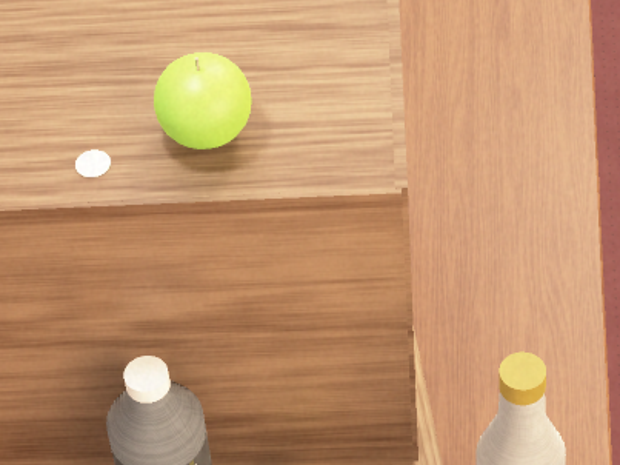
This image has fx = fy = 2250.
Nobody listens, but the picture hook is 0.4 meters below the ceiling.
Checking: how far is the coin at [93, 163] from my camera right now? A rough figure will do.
About 1.5 meters
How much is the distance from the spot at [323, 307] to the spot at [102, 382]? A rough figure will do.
About 0.2 meters
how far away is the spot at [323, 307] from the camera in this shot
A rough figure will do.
About 1.5 meters
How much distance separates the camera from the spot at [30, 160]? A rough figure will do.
About 1.5 meters
